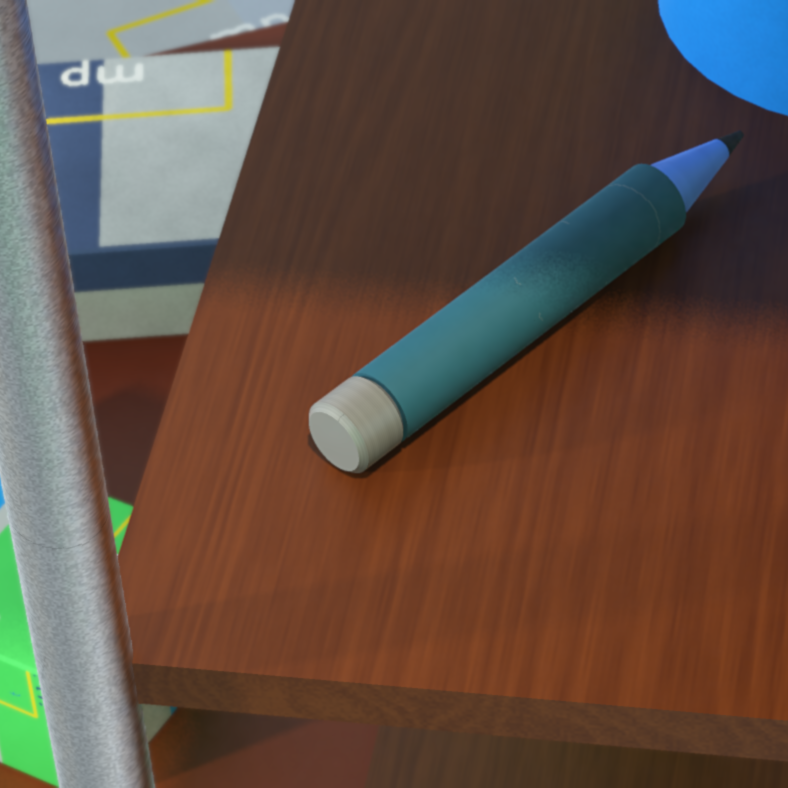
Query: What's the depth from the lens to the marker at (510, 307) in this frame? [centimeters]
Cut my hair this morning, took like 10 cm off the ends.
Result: Depth: 55 cm.
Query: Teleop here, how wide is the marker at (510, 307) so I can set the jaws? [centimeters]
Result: About 1.2 cm.
